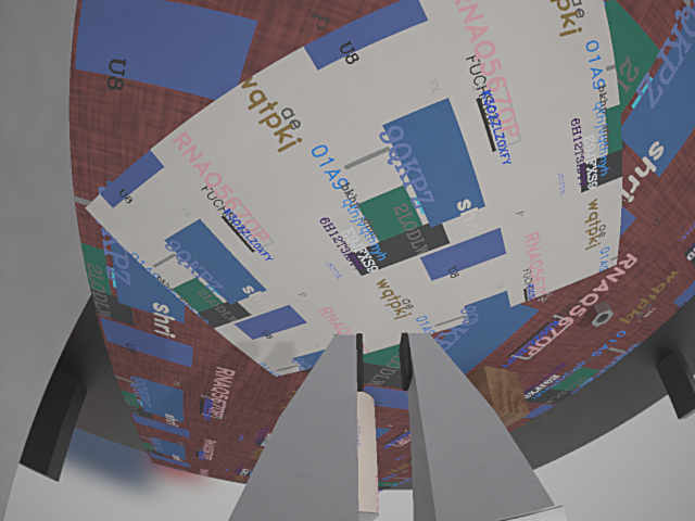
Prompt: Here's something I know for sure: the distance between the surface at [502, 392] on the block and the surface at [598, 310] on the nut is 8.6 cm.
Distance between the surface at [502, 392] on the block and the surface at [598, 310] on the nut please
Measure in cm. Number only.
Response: 8.6

